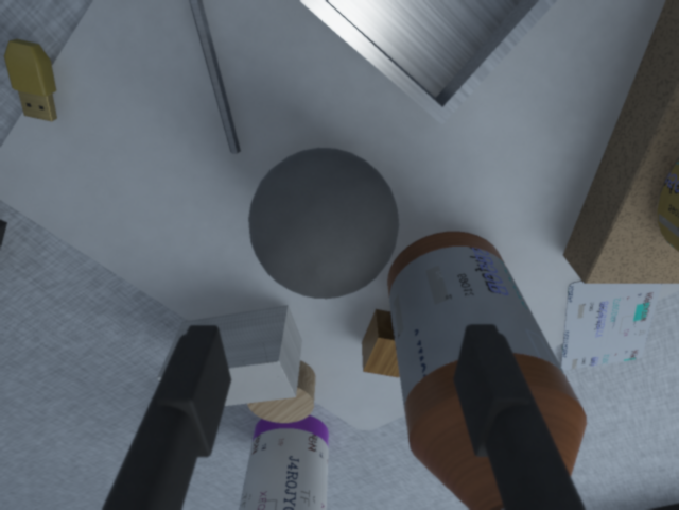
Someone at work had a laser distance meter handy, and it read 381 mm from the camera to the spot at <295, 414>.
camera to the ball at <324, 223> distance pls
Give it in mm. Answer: approximately 192 mm
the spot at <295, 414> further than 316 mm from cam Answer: yes
